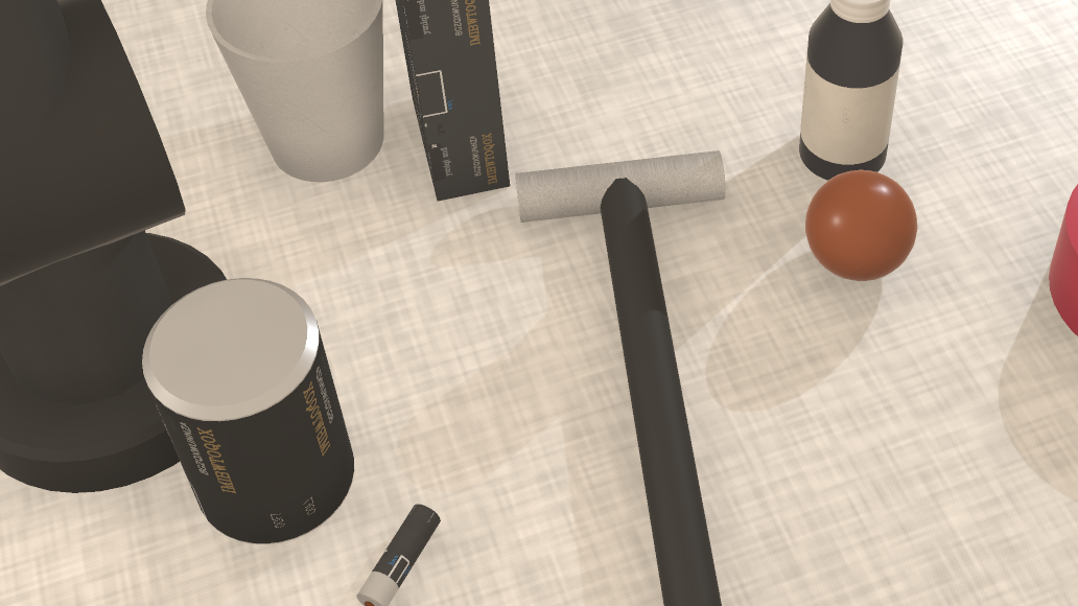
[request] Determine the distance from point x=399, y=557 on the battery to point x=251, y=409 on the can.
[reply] Somewhere around 10.8 cm.
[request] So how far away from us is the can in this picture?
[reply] The camera is 65.6 cm from the can.
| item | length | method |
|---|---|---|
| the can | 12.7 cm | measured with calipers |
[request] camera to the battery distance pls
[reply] Depth: 72.6 cm.
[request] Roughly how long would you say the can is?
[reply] You said it's 12.7 cm.
